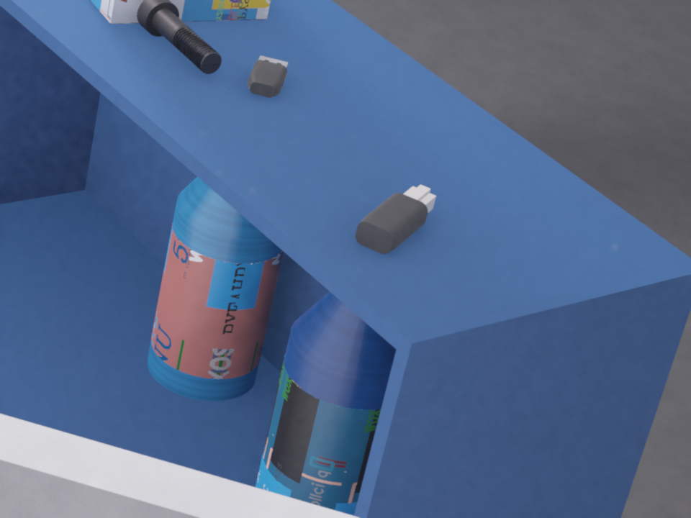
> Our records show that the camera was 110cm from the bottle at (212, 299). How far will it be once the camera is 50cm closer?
60cm
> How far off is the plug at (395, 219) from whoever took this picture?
86.6cm
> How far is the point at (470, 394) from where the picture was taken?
84.8cm
